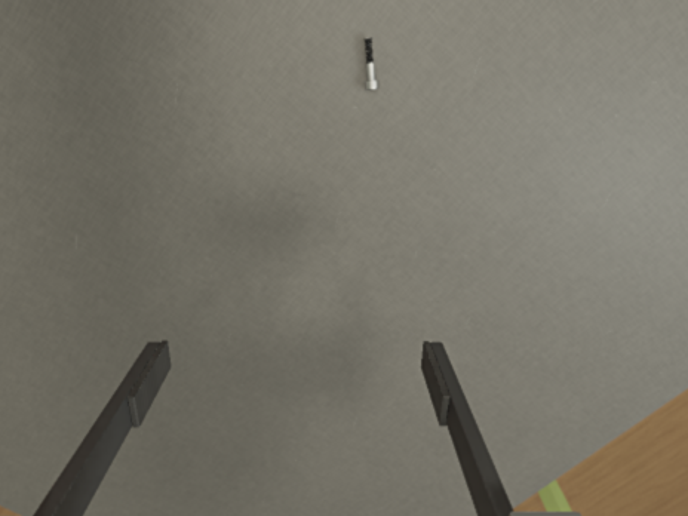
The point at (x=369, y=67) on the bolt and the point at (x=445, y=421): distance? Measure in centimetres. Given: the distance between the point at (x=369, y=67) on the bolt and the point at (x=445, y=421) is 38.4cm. 38.4cm.
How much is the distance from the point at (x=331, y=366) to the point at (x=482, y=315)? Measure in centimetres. Roughly 22.6cm.
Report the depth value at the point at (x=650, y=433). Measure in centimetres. Roughly 179.5cm.
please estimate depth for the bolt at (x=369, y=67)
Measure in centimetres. Roughly 44.8cm.
